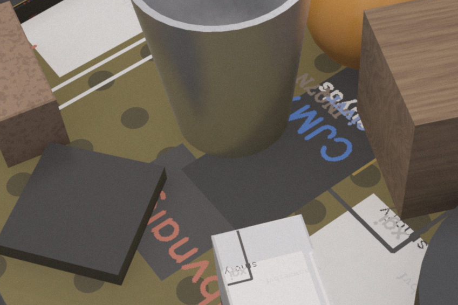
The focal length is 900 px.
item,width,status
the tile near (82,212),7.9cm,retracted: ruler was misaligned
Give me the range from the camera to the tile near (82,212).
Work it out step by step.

Real size ≈ 5.7 cm
Endpoints: (20, 194), (145, 226)
Apparent size = √((145 - 20)² + (226 - 194)²) = 129 px
Distance = focal length · real size / apparent size = 900 · 5.7 / 129 = 39.8 cm
